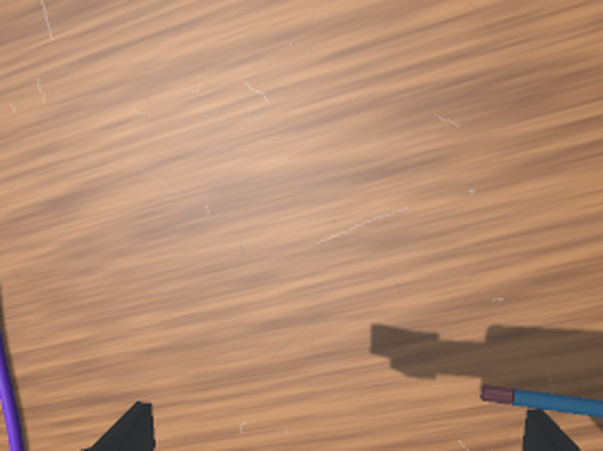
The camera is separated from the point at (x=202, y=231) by 249 mm.
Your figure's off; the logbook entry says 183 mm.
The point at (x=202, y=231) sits 183 mm from the camera.
